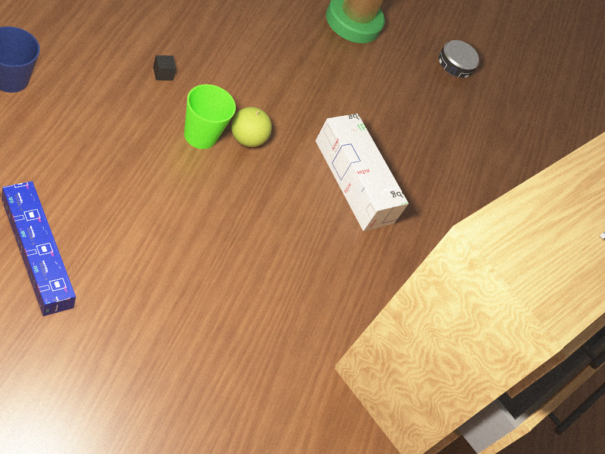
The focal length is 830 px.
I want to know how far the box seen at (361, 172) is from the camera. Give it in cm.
146.7
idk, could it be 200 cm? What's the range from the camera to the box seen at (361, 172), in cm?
146.7
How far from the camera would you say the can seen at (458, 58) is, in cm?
177.7
